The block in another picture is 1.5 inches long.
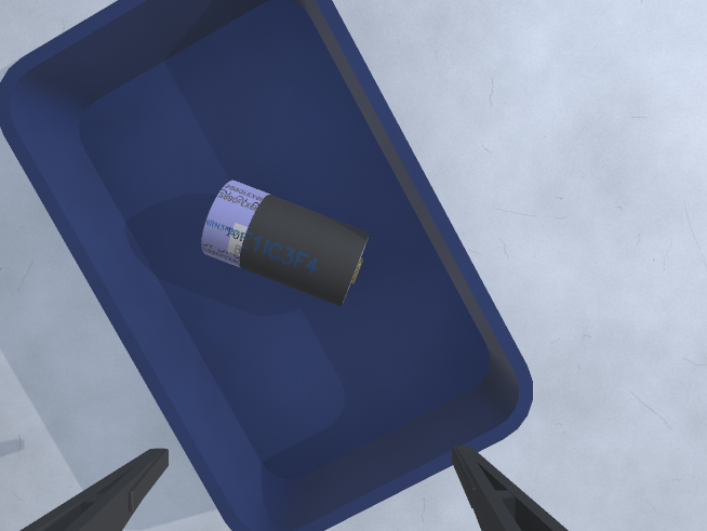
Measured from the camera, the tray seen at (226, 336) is 8.7 inches away.
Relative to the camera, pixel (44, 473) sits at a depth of 9.2 inches.
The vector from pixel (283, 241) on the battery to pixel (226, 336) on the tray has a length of 2.5 inches.
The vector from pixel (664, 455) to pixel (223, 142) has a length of 9.7 inches.
